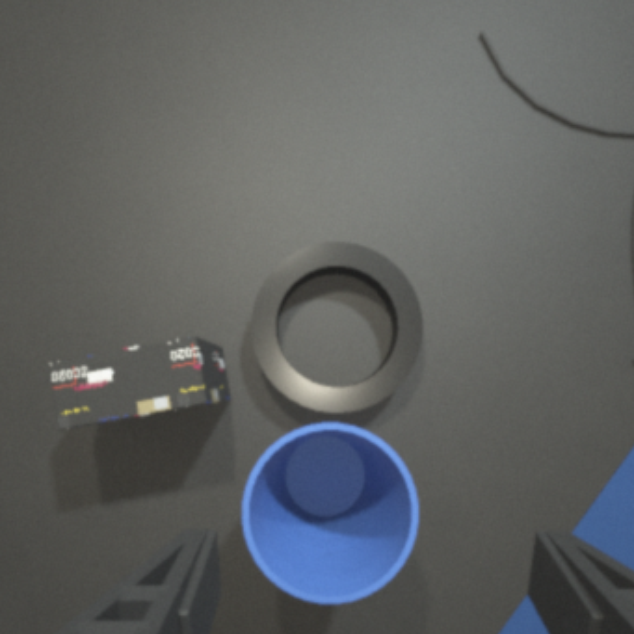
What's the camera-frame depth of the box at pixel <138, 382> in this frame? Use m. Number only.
0.235
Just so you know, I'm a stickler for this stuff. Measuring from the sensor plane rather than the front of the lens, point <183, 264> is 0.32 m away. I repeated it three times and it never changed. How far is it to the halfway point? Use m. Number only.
0.16
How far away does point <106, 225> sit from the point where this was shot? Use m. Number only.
0.324
